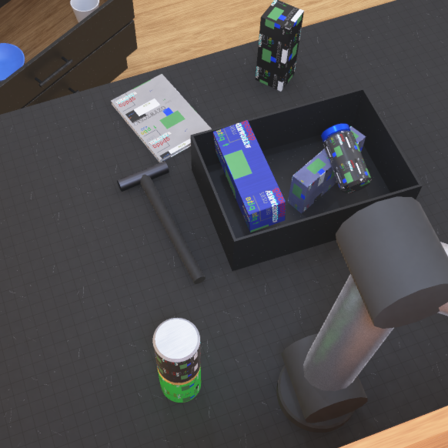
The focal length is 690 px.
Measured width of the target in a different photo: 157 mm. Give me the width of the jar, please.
About 60 mm

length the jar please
About 133 mm

